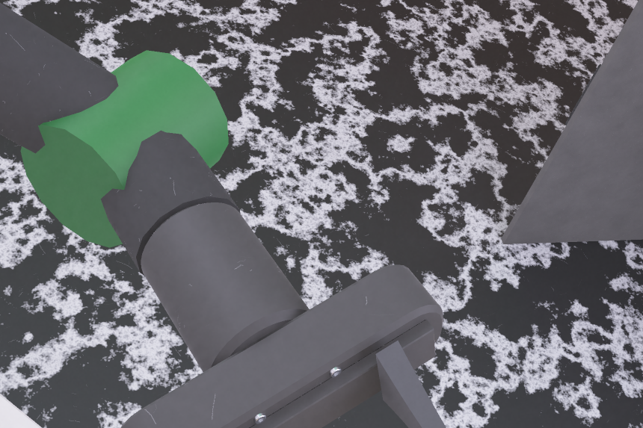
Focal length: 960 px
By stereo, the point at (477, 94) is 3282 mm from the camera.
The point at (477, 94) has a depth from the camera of 3282 mm.
